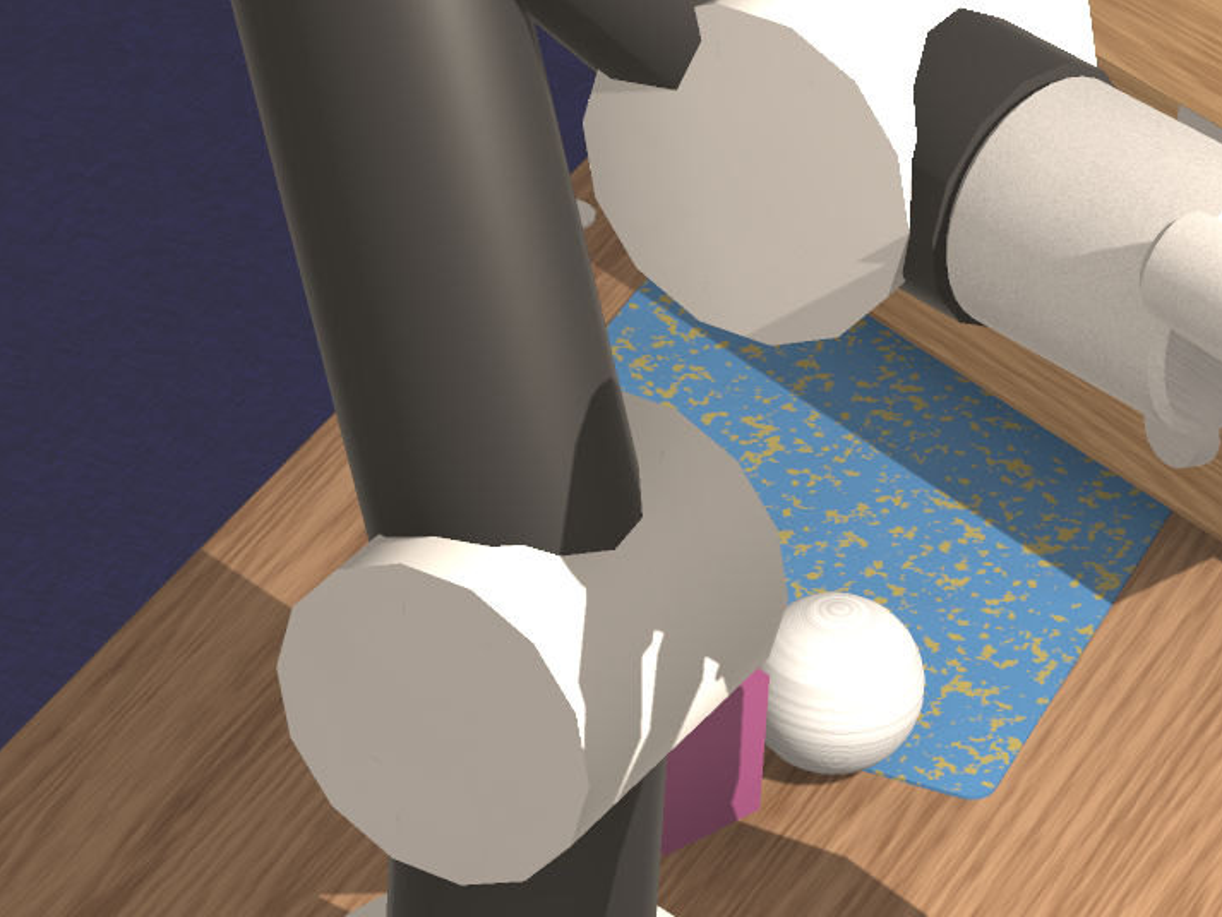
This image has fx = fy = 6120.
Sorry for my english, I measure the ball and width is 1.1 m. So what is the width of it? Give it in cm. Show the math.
1.1 m can't be right, so I'll go by the picture.
Distance from the camera ≈ 189.2 cm
Edges: (770, 689), (924, 675)
Size in pixels = √((924 - 770)² + (689 - 675)²) = 155 px
True size = distance from the camera × size in pixels / focal length = 189.2 × 155 / 6120 = 4.8 cm
